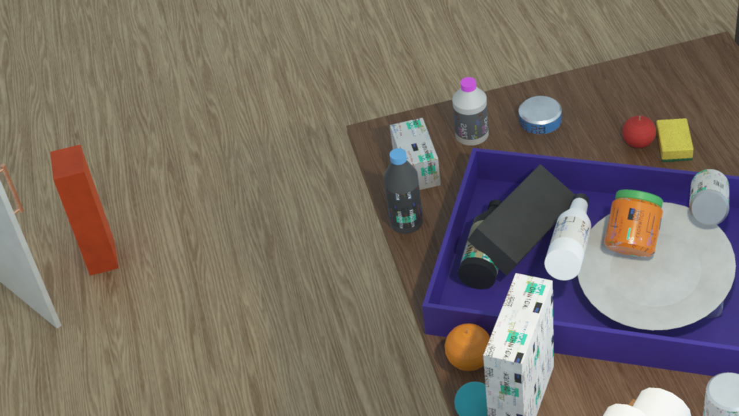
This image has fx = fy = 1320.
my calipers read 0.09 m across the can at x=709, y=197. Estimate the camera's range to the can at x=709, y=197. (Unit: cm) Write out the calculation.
True size = 9.0 cm (given)
Edges: (690, 197), (728, 197)
Apparent size = 728 - 690 = 38 px
Distance = focal length * true size / apparent size = 1320 * 9.0 / 38 = 312.6 cm
